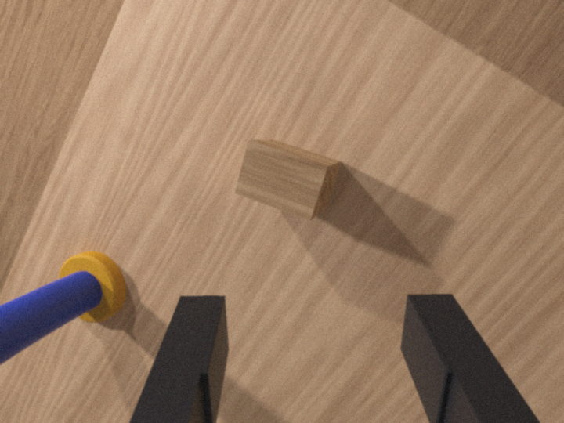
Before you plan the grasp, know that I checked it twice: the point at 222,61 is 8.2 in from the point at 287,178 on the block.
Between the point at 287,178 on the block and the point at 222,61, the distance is 8.2 in.
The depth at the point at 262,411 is 24.6 in.
